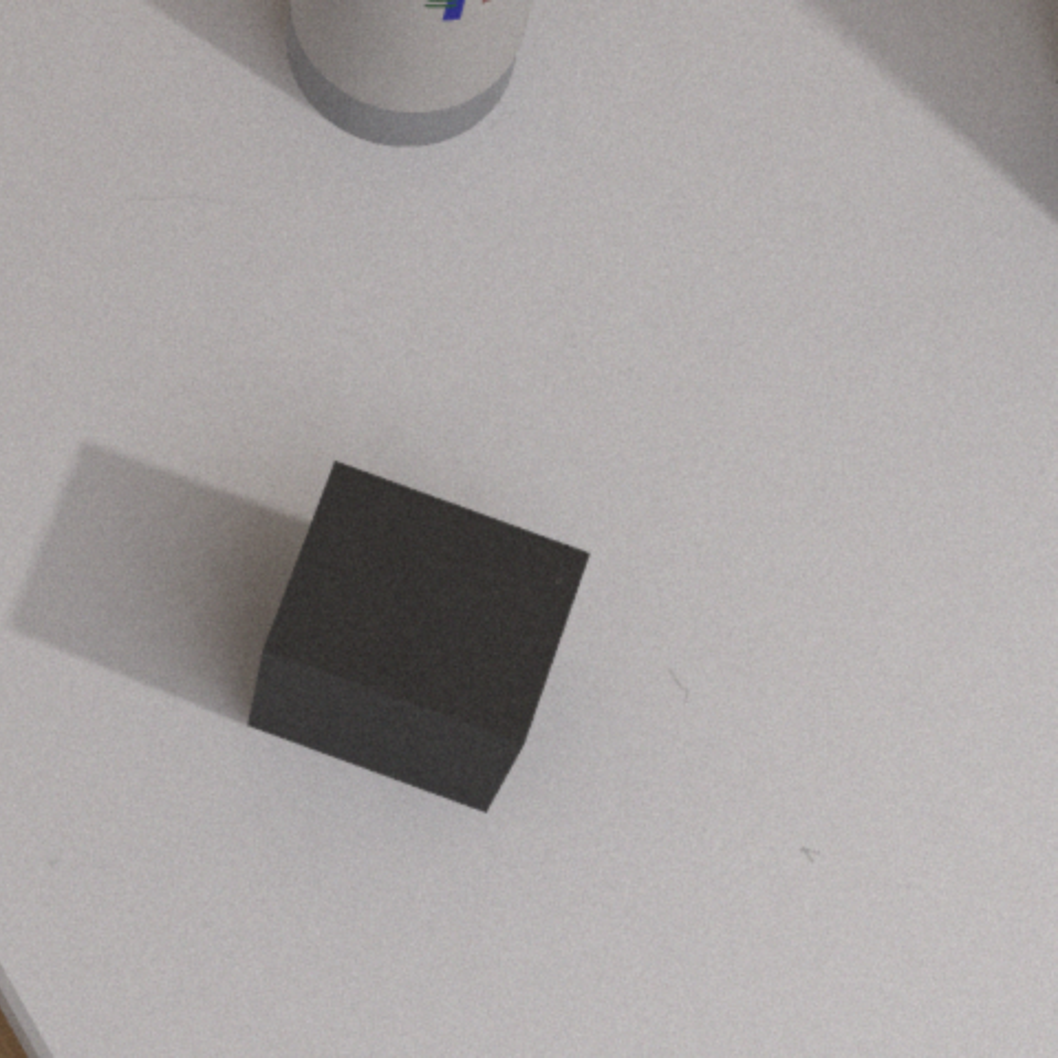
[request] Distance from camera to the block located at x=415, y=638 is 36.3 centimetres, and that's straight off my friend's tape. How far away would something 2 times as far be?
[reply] 72.6 centimetres.
